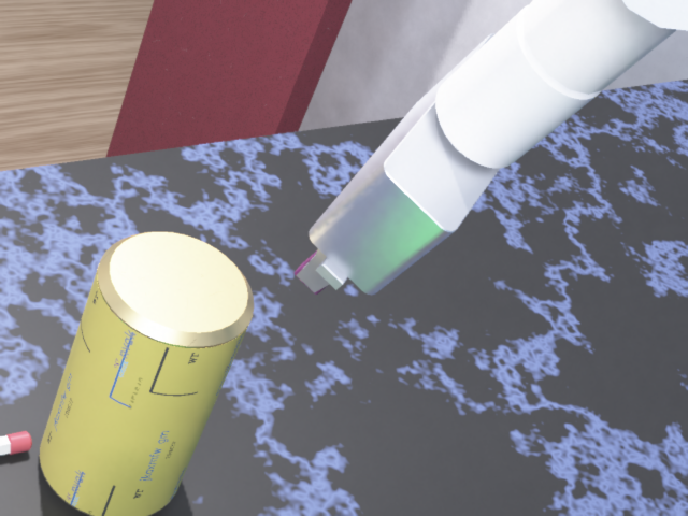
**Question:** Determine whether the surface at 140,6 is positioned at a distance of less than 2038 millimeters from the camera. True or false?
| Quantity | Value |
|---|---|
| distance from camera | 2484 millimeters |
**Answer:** false

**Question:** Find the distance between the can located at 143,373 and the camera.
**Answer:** 548 millimeters

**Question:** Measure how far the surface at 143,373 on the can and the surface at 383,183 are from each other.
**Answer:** 129 millimeters

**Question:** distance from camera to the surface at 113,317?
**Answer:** 541 millimeters

